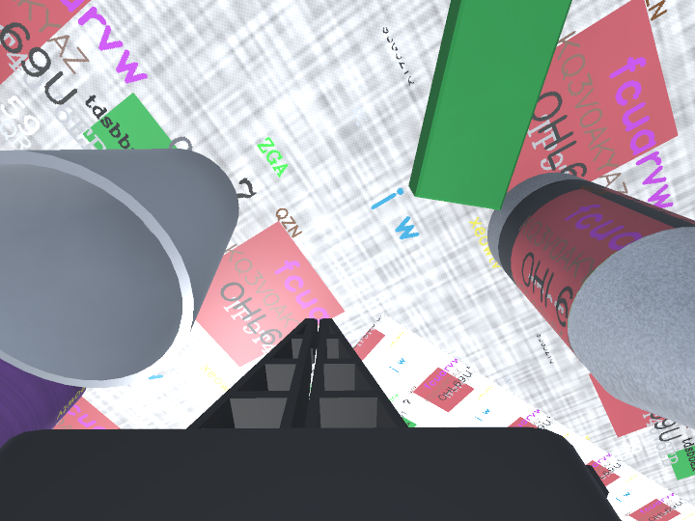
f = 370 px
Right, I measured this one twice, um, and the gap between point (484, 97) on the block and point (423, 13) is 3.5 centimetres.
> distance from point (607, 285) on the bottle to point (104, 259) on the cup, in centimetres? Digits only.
14.6
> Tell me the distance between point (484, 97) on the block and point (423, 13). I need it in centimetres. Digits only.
3.5
